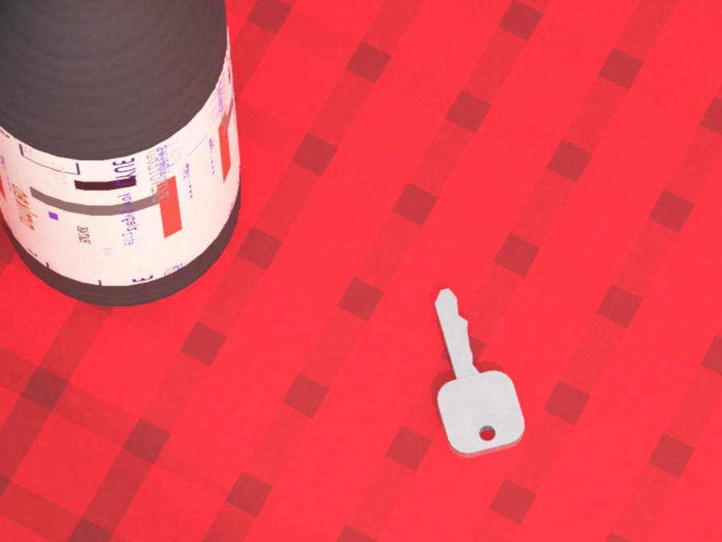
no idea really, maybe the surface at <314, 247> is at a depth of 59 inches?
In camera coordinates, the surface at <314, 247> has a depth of 36.8 inches.
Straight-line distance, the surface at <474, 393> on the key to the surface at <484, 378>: 0.2 inches.
